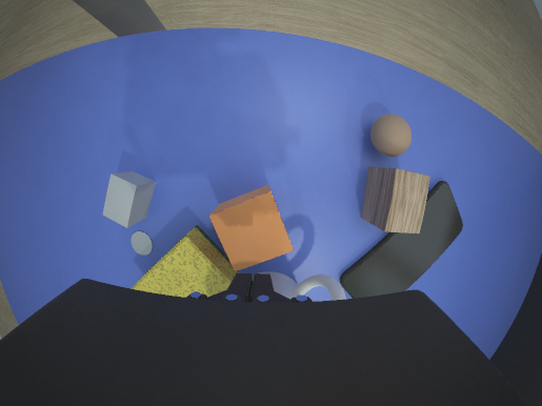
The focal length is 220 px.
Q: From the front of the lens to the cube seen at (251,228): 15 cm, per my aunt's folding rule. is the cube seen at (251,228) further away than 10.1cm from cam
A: Yes.
